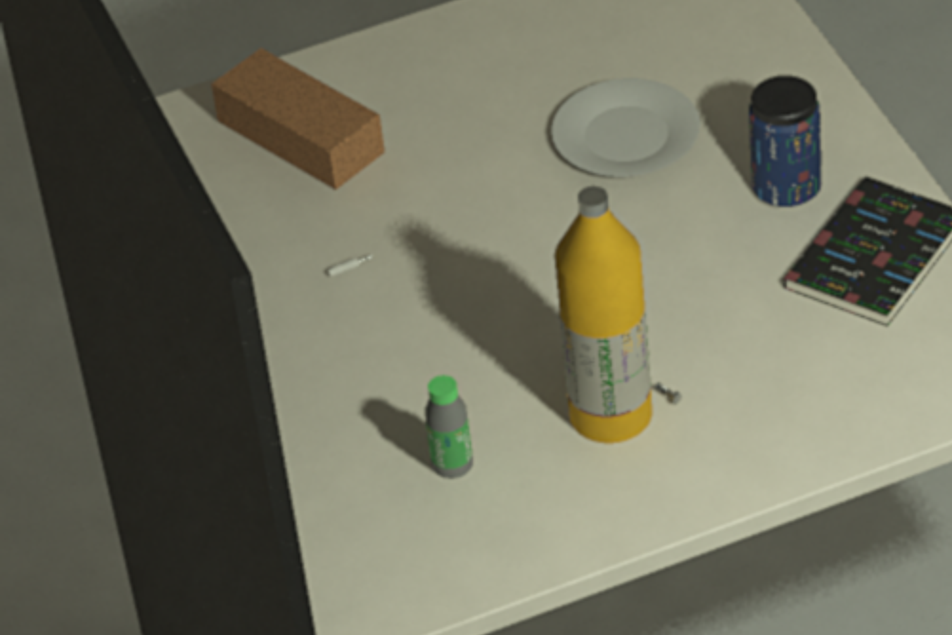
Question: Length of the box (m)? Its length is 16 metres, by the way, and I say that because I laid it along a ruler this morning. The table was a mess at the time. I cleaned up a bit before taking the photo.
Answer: About 0.2 metres, going by the photo. Is 16 metres a typo?

